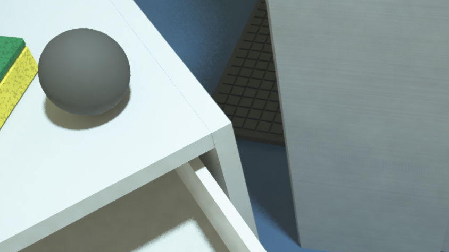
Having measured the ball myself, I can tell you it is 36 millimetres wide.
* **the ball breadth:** 36 millimetres
